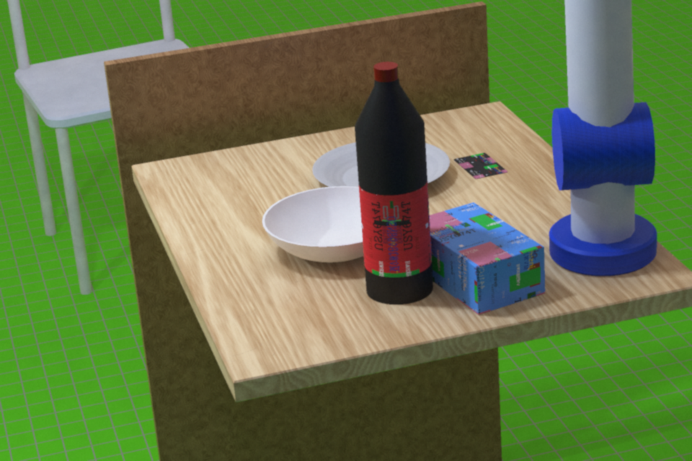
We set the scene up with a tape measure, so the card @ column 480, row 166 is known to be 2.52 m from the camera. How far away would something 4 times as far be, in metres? 10.08 m.
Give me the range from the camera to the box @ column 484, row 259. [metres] Roughly 2.08 m.
